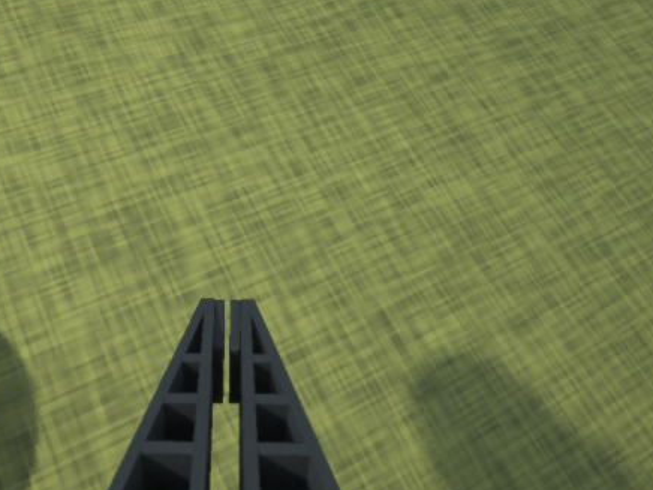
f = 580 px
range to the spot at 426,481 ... 199 mm
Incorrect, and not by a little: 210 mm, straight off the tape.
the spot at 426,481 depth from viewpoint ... 210 mm
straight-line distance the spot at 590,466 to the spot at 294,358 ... 114 mm
